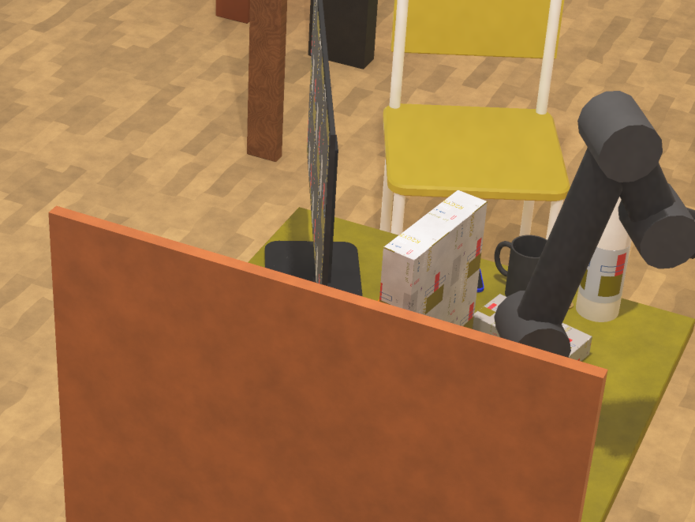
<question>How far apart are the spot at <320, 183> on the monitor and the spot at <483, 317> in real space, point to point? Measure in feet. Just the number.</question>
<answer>1.3</answer>
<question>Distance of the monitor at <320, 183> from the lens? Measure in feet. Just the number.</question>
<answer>8.7</answer>
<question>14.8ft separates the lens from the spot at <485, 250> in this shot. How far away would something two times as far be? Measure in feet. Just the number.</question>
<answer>29.6</answer>
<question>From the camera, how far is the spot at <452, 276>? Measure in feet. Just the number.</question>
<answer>8.6</answer>
